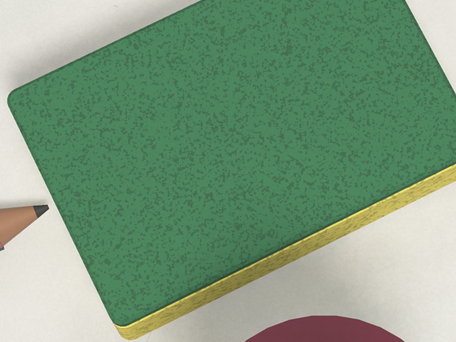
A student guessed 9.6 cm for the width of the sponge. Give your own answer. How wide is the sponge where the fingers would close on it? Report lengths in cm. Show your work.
Depth ≈ 59.9 cm
Endpoints: (186, 7), (307, 254)
Apparent span = sqrt((307 - 186)^2 + (254 - 7)^2) = 275 px
Focal length ≈ 2130 px
Actual span = depth * apparent span / focal length = 59.9 * 275 / 2130 = 7.7 cm
